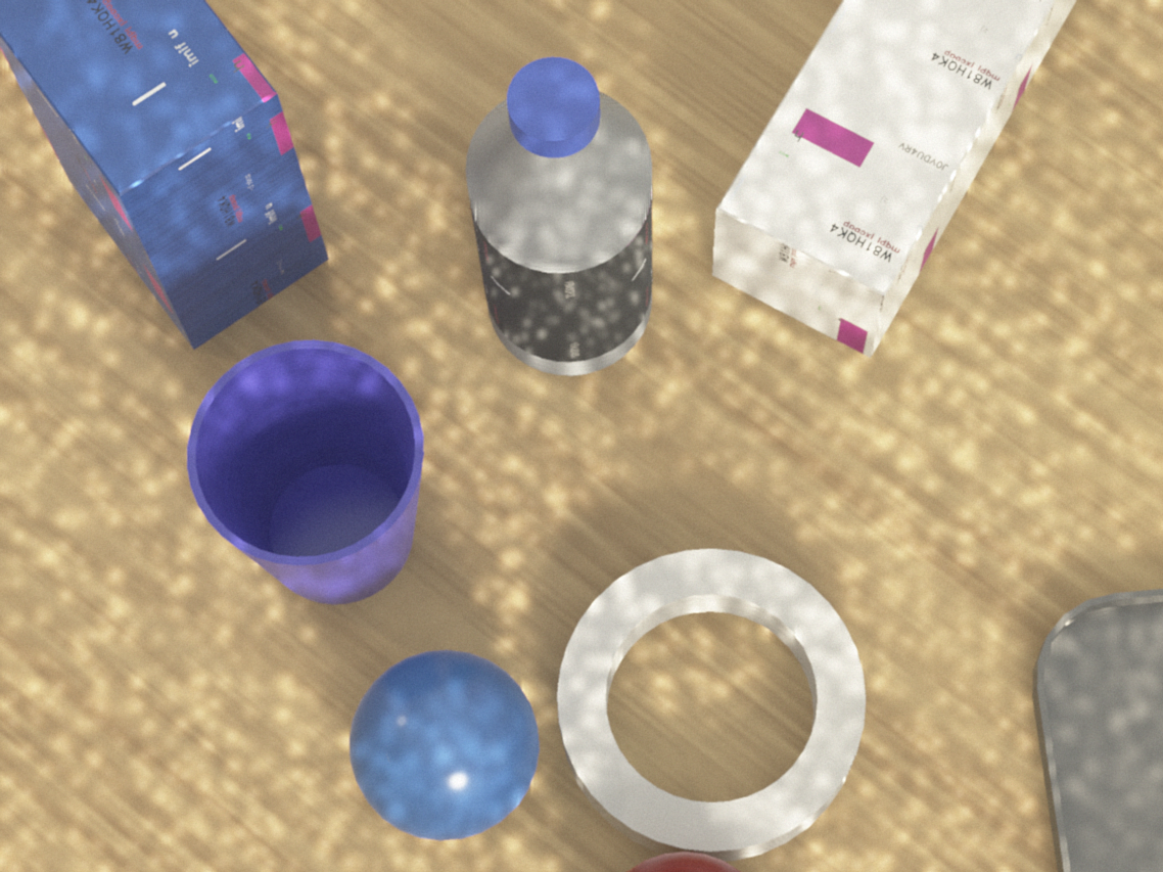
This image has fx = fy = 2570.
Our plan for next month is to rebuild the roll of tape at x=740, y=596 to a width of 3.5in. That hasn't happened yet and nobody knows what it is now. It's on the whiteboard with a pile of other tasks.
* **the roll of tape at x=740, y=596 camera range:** 36.7in
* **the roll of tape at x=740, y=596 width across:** 4.3in
